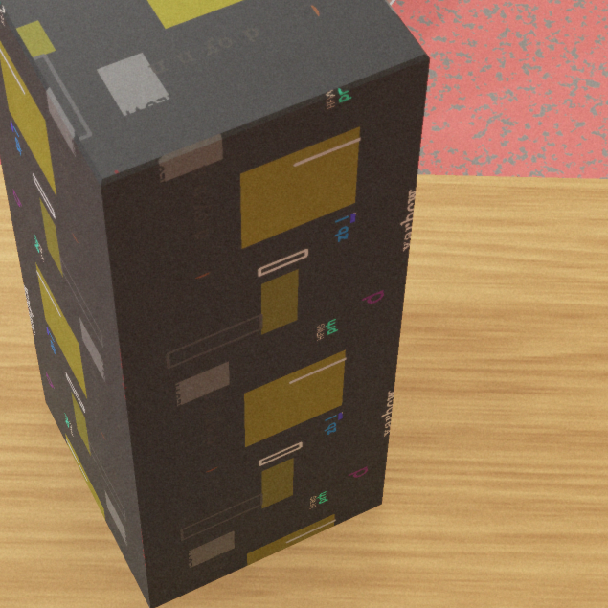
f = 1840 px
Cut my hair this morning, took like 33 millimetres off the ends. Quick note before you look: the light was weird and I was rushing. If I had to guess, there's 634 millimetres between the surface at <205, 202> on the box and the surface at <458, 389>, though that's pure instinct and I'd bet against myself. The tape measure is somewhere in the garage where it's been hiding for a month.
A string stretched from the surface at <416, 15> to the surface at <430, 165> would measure 121 millimetres.
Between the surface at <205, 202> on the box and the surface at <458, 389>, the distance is 189 millimetres.
